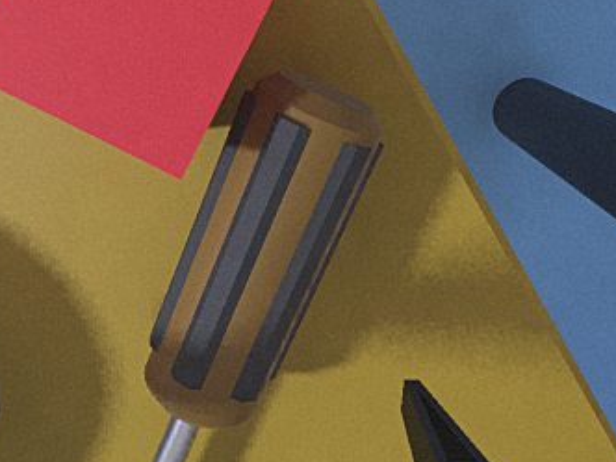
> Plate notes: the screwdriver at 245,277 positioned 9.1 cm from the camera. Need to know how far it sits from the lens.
The camera is 9.1 cm from the screwdriver at 245,277.
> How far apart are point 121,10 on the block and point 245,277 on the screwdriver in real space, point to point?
I get 3.8 cm.
